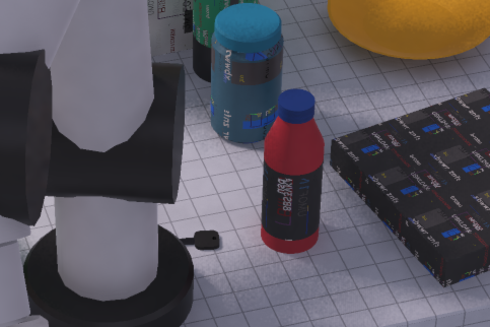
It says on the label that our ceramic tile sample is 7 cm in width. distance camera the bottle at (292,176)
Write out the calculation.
True size ≈ 4.8 cm
Edges: (263, 169), (321, 172)
Size in the image = √((321 - 263)² + (172 - 169)²) = 58 px
Focal length ≈ 1970 px
Depth = focal length · true size / size in the image = 1970 · 4.8 / 58 = 163.0 cm
